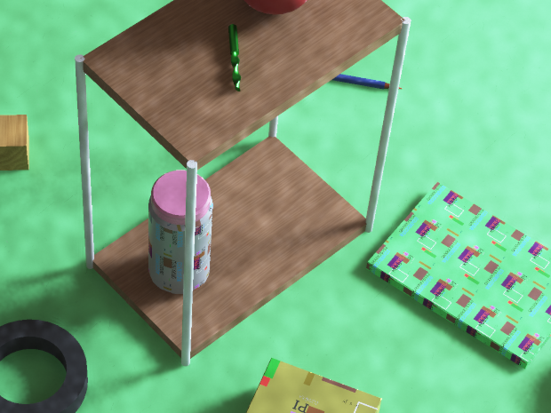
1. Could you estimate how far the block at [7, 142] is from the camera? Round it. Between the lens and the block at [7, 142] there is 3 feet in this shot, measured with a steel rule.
3 feet
